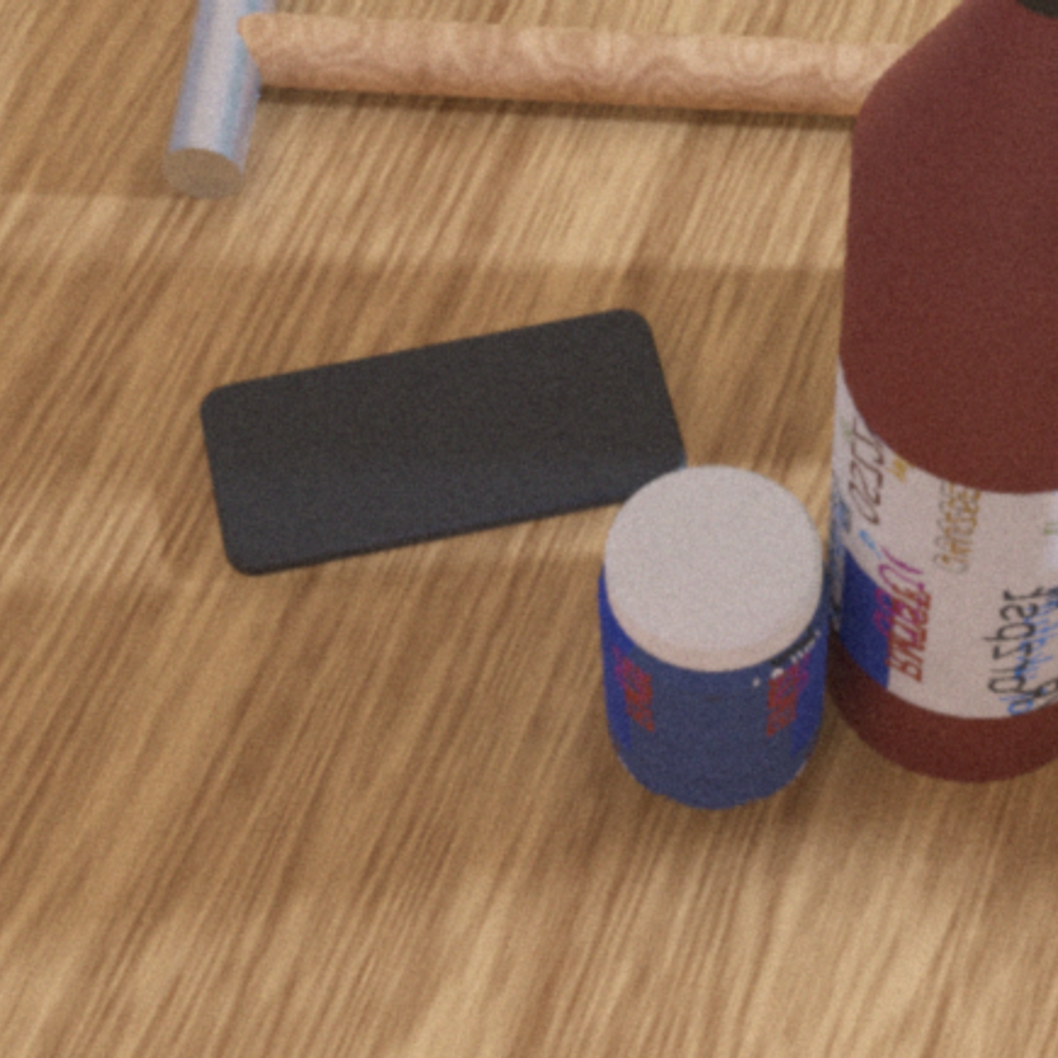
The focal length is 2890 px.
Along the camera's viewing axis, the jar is 30.2 inches out.
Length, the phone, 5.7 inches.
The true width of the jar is 2.4 inches.
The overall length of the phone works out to 5.7 inches.
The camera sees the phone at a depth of 35.6 inches.
